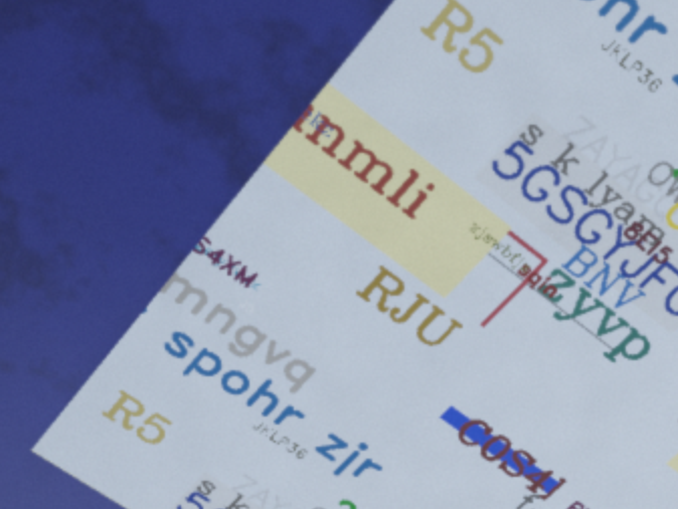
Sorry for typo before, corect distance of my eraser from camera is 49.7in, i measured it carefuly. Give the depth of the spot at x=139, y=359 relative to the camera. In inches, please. around 9.3in
